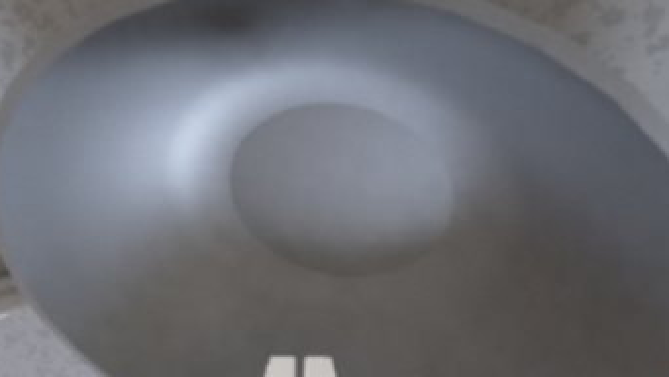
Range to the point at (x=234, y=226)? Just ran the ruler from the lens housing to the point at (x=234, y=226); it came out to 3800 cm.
About 16 cm, going by the photo. Is 3800 cm a typo?
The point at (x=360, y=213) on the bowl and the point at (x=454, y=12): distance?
9 cm
